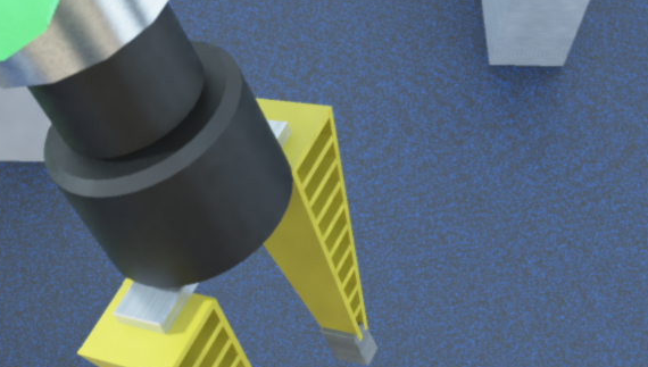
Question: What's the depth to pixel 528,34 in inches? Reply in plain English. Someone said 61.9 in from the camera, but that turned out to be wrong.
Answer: It's about 75.9 in away.

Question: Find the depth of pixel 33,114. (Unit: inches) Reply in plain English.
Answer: Pixel 33,114 sits about 68.2 in away.

